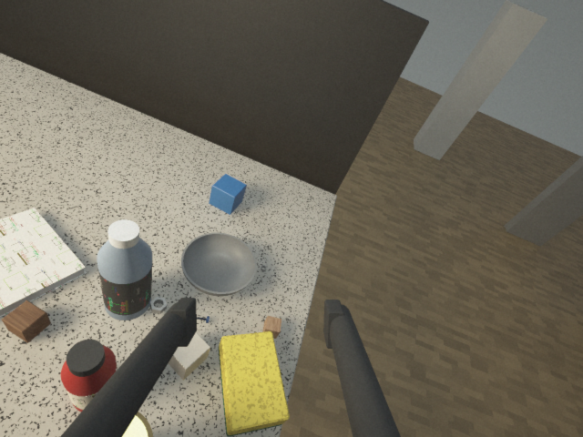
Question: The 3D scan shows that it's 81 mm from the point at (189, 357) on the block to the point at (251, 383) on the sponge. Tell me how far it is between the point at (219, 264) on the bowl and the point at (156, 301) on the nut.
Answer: ~111 mm.

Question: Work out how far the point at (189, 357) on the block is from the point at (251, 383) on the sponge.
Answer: 81 mm.

